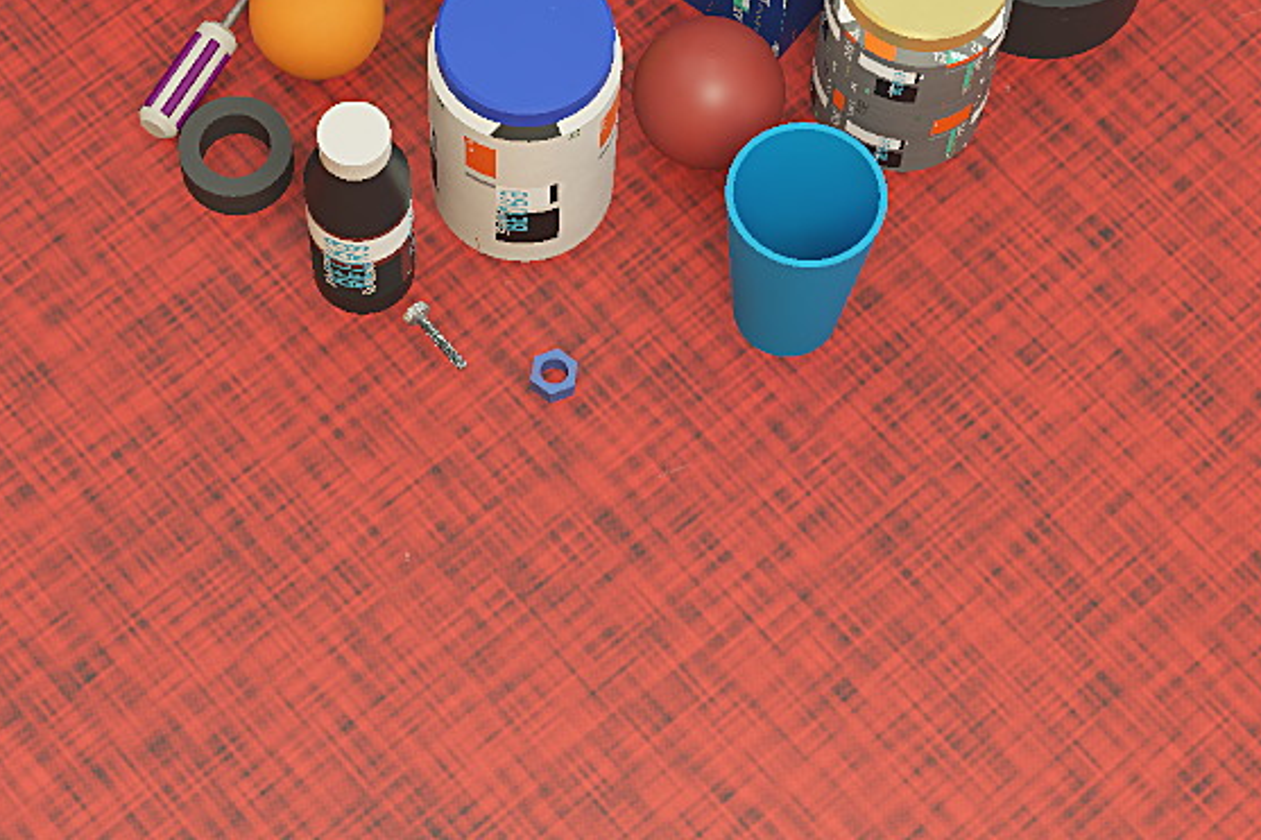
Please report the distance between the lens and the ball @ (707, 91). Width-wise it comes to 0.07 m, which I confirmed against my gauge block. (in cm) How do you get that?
Actual size = 7.0 cm, as given
Edges: (649, 139), (765, 40)
Size in pixels = sqrt((765 - 649)**2 + (139 - 40)**2) = 153 px
Focal length ~ 3440 px
Depth = focal length * actual size / size in pixels = 3440 * 7.0 / 153 = 157.4 cm
